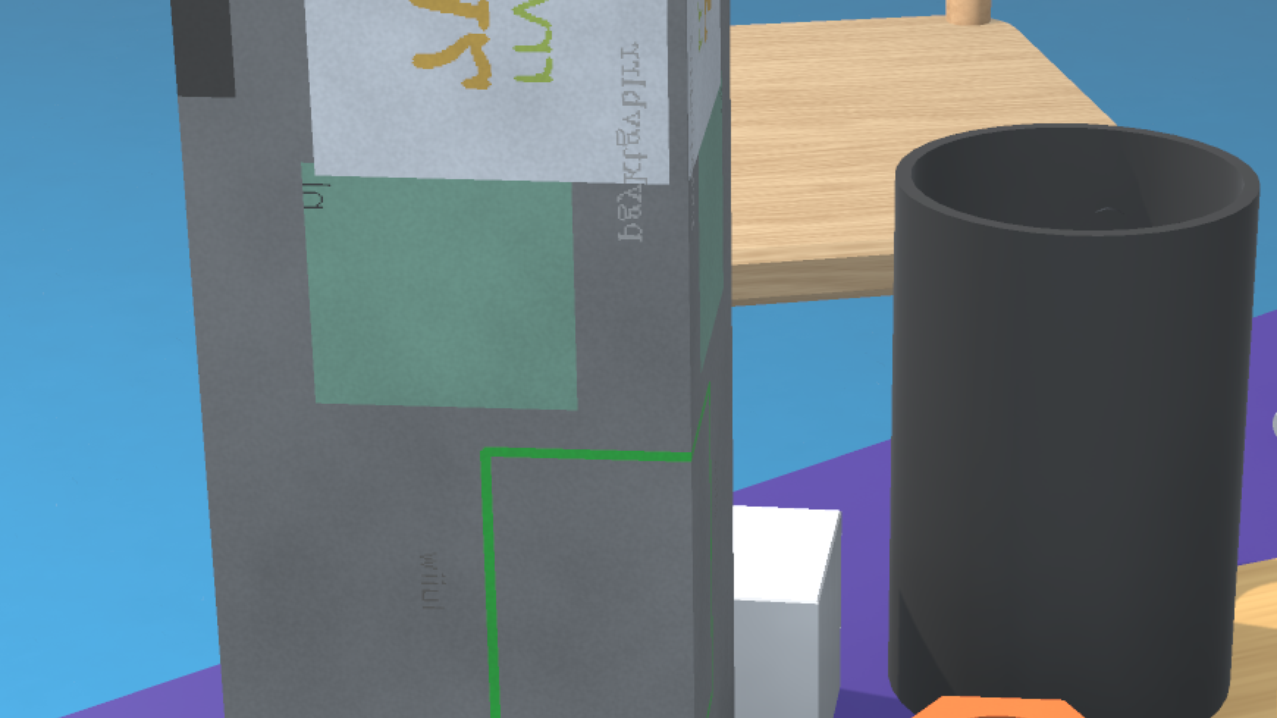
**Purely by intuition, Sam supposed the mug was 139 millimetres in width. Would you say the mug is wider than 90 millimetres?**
No.

